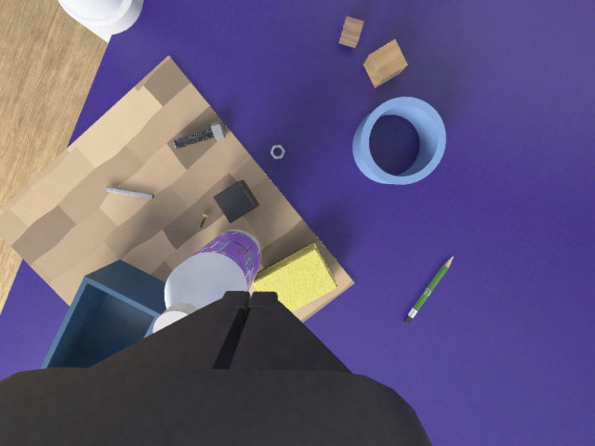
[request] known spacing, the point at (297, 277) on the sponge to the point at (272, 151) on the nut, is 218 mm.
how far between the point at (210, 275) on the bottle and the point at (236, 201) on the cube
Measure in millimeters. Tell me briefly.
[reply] 178 mm
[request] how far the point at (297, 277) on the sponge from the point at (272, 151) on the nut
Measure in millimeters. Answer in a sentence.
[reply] The stated value is 218 mm.
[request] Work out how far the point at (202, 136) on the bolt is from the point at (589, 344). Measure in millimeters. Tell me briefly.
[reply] Straight line: 827 mm.
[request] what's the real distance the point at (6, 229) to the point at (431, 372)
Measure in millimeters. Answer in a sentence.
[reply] I get 840 mm.
